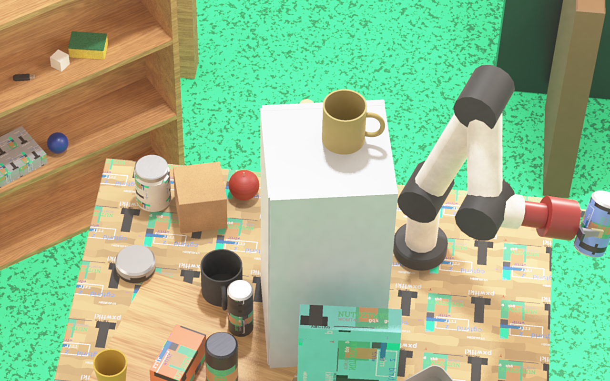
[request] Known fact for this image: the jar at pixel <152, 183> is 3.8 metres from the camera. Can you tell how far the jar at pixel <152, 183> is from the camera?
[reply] You said it's 3.8 metres.
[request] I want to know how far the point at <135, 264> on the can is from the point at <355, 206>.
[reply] Straight line: 0.66 metres.
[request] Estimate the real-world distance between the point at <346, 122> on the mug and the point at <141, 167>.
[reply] 0.72 metres
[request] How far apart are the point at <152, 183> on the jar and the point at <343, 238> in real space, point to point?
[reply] I get 0.62 metres.
